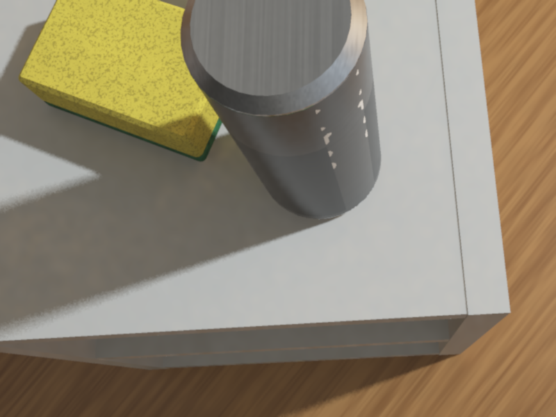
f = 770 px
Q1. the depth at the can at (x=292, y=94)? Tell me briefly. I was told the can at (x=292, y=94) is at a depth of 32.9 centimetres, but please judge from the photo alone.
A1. Roughly 20.7 centimetres.

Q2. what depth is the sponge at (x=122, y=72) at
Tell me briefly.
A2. Maybe 33.2 centimetres.

